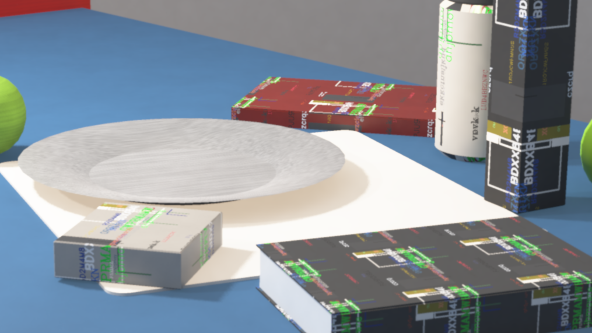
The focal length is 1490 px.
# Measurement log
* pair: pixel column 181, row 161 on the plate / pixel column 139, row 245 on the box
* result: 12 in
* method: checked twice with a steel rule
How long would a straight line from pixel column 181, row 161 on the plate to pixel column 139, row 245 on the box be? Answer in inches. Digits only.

12

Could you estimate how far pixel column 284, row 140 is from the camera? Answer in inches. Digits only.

53

